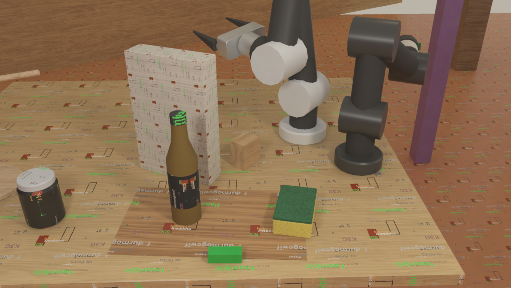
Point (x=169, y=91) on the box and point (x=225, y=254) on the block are 36 centimeters apart.
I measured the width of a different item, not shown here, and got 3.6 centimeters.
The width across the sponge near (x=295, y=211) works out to 8 centimeters.
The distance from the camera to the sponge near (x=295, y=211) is 90 centimeters.
